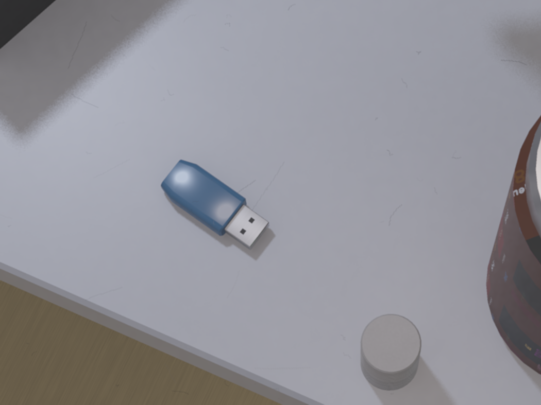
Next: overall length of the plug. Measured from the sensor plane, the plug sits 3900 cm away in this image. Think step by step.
3900 cm can't be right, so I'll go by the picture.
Depth ≈ 66.2 cm
Edge pixels: (169, 172), (260, 236)
Apparent size = √((260 - 169)² + (236 - 172)²) = 111 px
Focal length ≈ 1790 px
True size = depth · apparent size / focal length = 66.2 · 111 / 1790 = 4.1 cm
